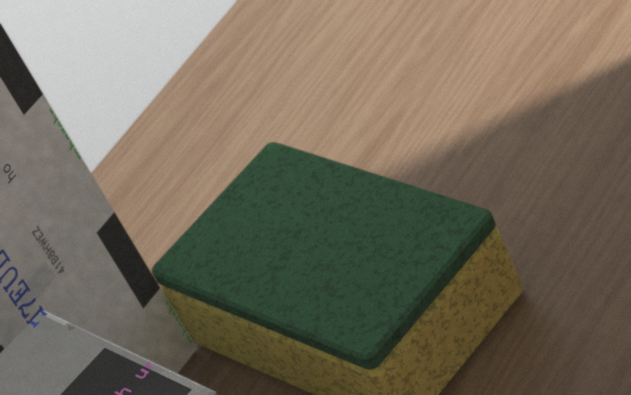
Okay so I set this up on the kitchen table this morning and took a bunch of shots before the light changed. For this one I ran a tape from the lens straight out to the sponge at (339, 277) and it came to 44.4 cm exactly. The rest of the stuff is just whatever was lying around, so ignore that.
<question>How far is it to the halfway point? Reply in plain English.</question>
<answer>That comes to 22.2 cm.</answer>
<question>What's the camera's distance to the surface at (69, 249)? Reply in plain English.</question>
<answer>The surface at (69, 249) sits 44.5 cm from the camera.</answer>
